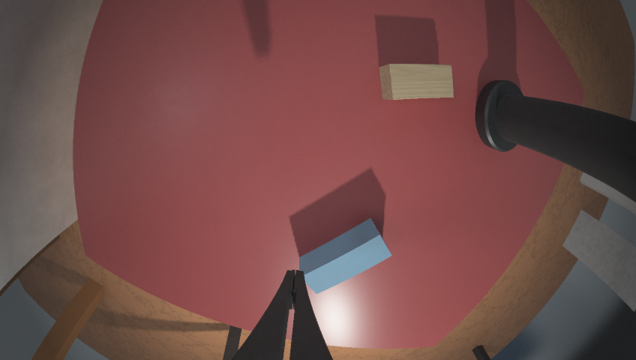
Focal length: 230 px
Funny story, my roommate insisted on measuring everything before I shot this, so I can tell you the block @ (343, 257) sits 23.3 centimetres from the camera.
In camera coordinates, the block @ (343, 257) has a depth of 23.3 centimetres.
